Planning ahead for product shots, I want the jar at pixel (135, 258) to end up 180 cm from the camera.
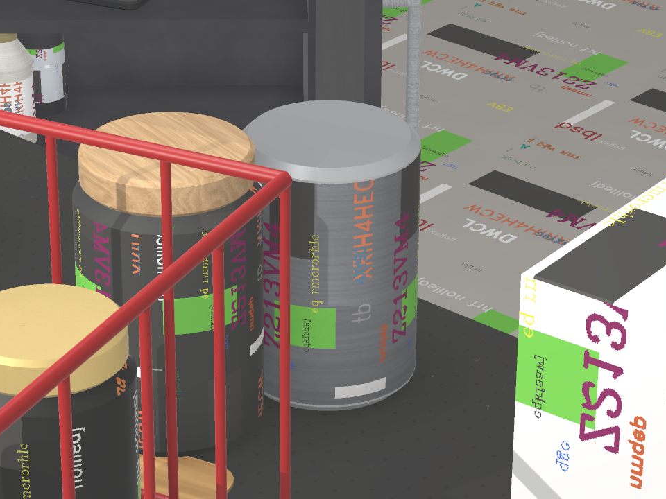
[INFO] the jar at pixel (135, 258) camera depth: 97.7 cm
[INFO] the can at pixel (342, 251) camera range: 102.1 cm
